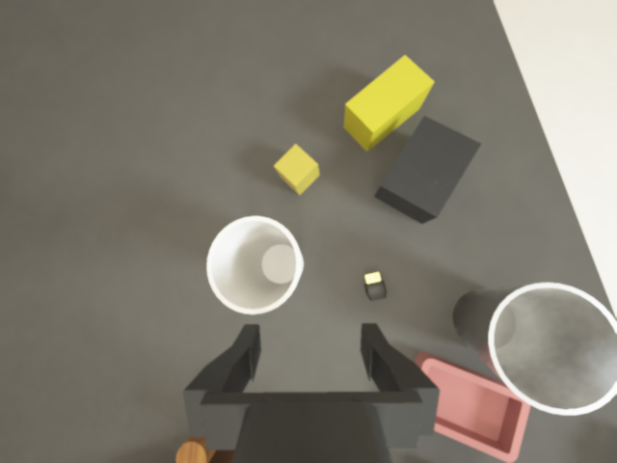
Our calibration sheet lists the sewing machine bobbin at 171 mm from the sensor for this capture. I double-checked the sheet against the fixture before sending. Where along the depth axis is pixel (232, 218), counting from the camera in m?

0.28 metres.

